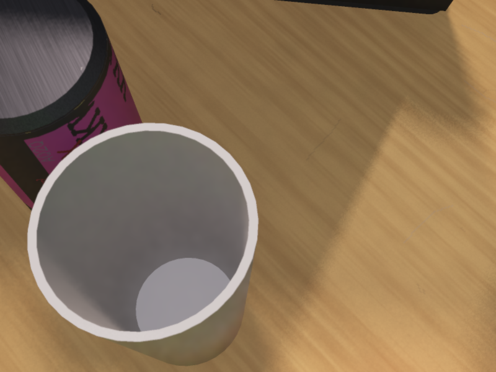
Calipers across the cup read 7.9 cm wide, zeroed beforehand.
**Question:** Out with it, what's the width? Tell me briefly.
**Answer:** The true width of the cup is 7.9 cm.

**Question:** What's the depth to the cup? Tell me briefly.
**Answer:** Measured from the camera, the cup is 33.1 cm away.

